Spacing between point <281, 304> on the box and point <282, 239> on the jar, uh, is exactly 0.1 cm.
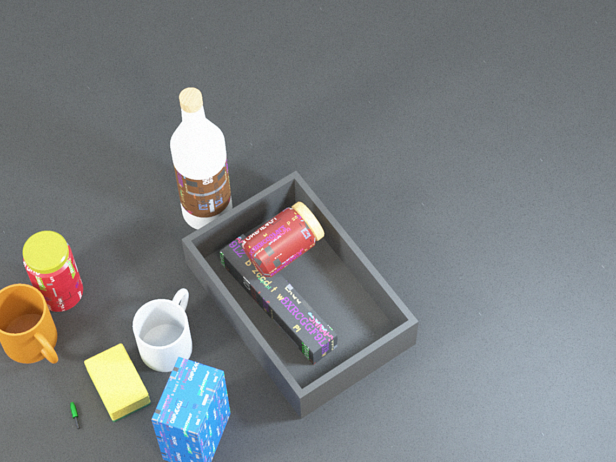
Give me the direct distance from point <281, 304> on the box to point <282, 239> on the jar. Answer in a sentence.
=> About 0.1 metres, going by the photo. Is 0.1 cm a typo?
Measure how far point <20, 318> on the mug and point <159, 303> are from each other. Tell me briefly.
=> Somewhere around 0.22 metres.
